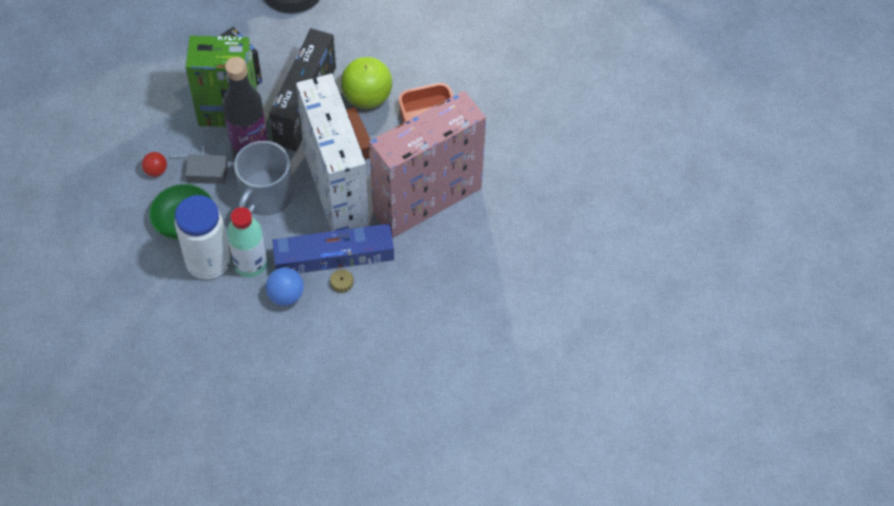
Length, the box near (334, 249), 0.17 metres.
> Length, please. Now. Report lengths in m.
0.17 metres
